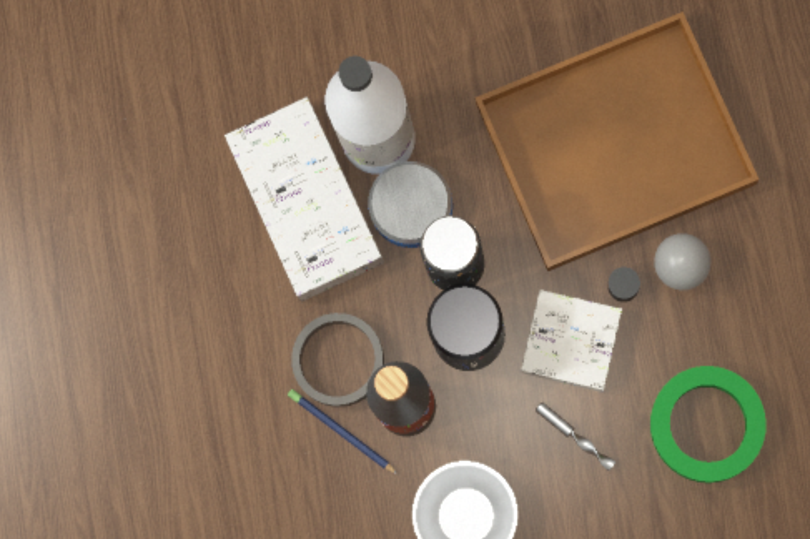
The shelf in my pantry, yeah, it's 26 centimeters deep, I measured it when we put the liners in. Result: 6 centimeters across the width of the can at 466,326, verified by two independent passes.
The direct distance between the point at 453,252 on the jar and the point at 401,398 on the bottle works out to 14 centimeters.
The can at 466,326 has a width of 6 centimeters.
